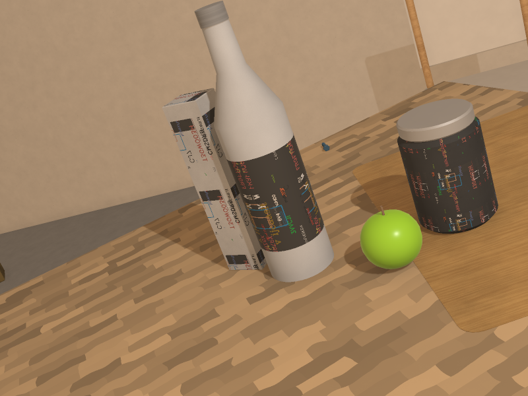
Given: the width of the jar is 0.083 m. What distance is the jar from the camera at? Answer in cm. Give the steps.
Real span: about 8.3 cm (given)
Endpoints: (407, 177), (487, 157)
Span in the image = sqrt((487 - 407)^2 + (177 - 157)^2) = 82 px
Focal length: about 650 px
Distance = focal length * real span / span in the image = 650 * 8.3 / 82 = 65.8 cm
